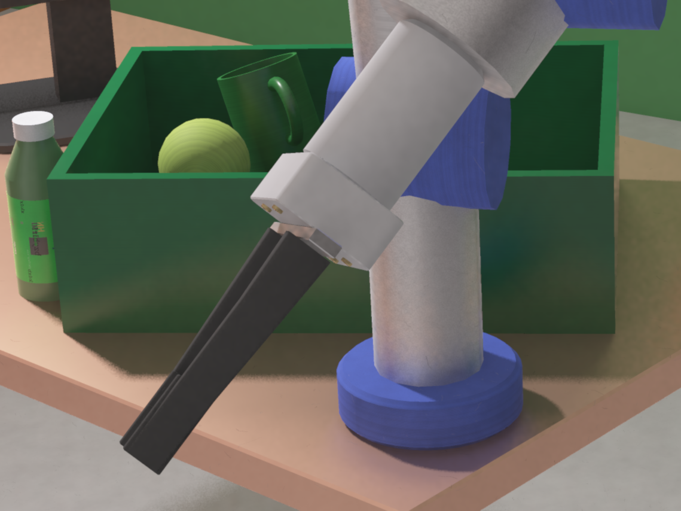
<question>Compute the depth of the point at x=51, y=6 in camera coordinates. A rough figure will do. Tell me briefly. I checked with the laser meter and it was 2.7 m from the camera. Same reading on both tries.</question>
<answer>2.7 m.</answer>
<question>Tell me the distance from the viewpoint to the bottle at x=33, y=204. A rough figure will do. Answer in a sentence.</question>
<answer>The depth is 2.2 m.</answer>
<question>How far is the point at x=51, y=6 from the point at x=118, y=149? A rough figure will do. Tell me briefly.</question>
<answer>0.4 m</answer>
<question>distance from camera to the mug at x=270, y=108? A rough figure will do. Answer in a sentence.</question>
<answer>It's 2.3 m away.</answer>
